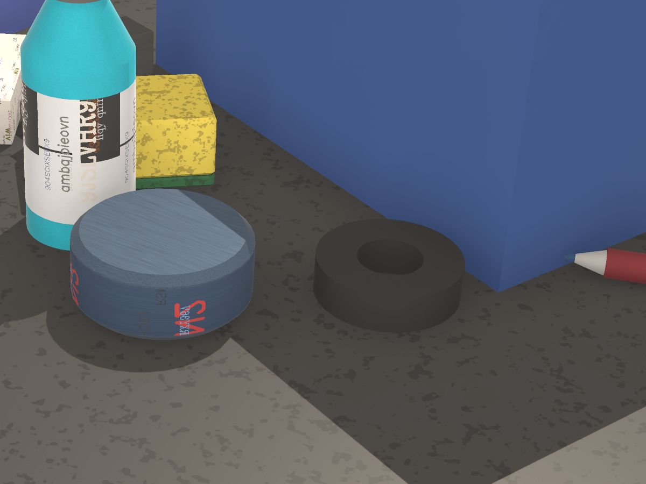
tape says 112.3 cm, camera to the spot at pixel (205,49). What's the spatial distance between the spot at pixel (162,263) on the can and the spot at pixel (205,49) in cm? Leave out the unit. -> 29.4
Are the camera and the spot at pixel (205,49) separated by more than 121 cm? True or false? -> False.
